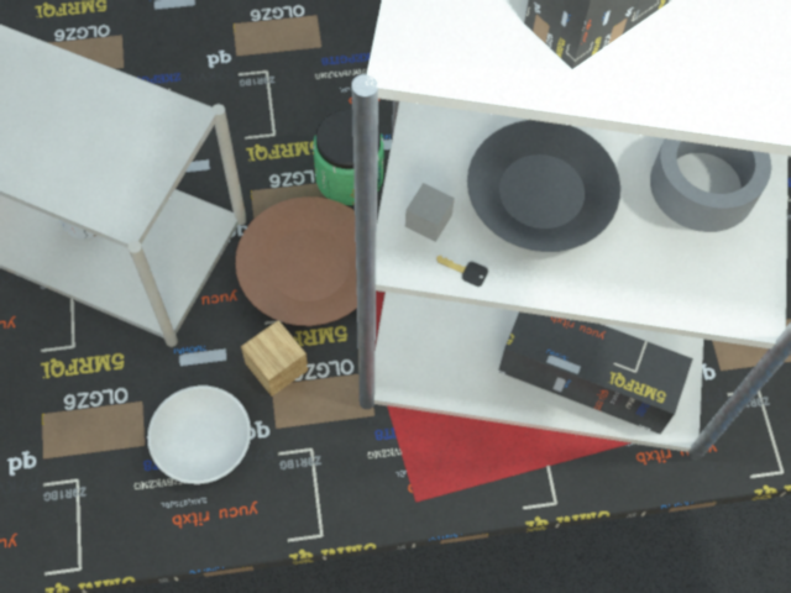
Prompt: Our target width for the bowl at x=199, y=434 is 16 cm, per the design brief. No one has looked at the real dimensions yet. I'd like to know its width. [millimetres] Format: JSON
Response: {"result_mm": 117}

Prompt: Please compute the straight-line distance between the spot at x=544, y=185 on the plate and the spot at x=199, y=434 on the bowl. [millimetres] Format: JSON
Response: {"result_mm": 523}

